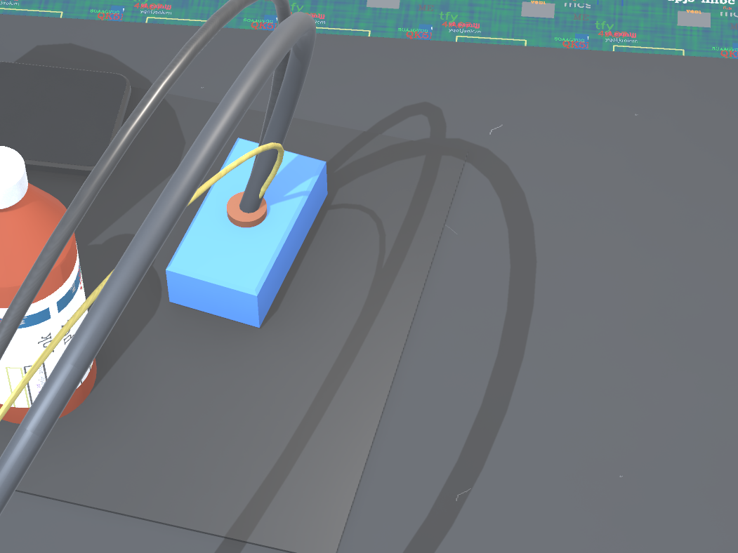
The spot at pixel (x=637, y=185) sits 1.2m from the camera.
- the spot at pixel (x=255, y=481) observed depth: 1.1m
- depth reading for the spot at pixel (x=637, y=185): 1.2m
